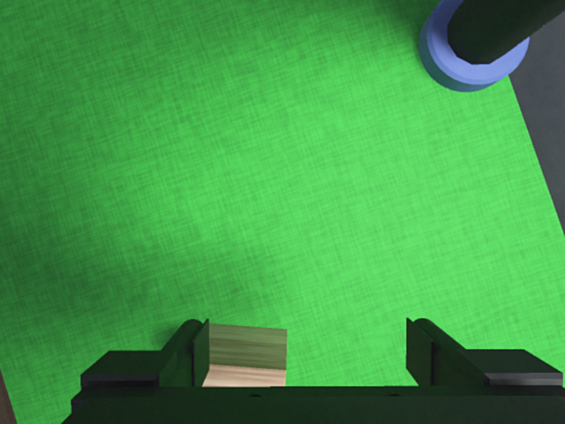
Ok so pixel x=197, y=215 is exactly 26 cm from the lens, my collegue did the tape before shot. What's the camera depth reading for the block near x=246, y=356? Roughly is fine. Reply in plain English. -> That's 20 cm.
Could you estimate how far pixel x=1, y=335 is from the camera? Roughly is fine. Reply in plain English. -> Depth: 26 cm.
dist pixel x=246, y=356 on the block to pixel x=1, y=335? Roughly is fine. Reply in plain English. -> Straight line: 24 cm.
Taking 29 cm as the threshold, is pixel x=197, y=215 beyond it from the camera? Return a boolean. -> False
